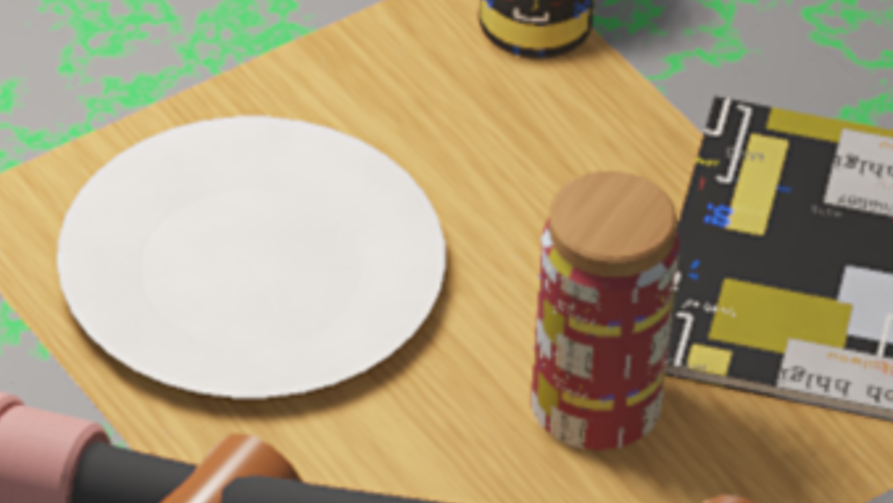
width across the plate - 0.21 m
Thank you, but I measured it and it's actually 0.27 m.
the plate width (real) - 0.27 m
